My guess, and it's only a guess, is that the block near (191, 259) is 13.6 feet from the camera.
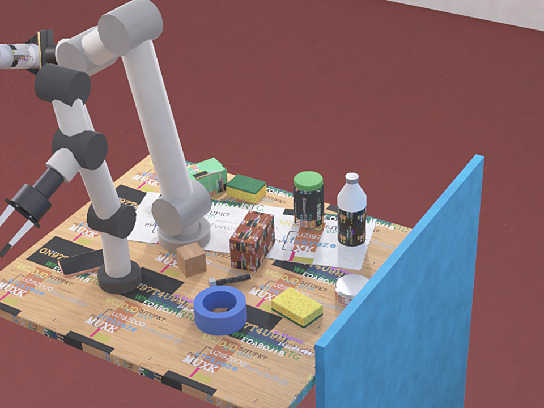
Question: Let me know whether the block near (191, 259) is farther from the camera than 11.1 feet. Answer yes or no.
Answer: no

